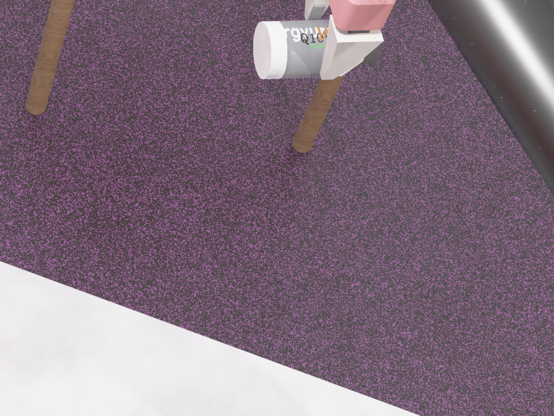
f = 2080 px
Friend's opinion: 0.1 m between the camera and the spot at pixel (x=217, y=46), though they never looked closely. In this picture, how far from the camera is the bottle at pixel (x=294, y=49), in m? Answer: 1.85
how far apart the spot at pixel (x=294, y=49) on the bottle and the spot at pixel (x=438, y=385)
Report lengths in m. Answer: 1.03
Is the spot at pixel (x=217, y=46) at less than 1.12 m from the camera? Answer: No
